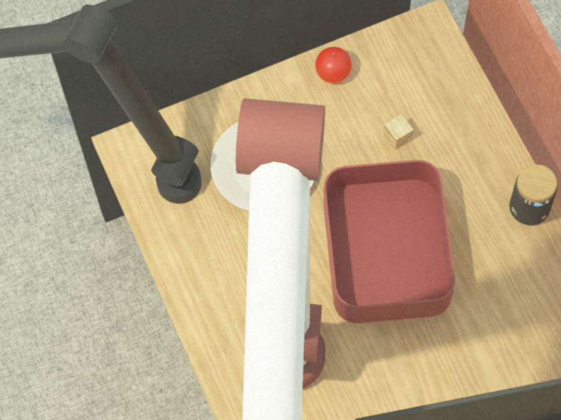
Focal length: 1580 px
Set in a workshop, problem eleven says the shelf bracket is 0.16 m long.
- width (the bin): 0.2 m
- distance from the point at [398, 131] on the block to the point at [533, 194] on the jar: 0.3 m
